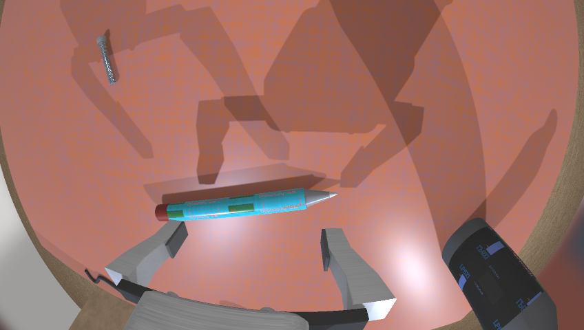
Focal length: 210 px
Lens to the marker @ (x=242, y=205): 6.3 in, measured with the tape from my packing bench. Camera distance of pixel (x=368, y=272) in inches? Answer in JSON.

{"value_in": 3.9}

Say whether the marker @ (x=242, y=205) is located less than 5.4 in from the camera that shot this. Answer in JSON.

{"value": false}

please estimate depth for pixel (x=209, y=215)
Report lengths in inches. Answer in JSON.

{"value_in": 6.4}

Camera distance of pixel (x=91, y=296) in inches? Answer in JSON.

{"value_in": 18.4}

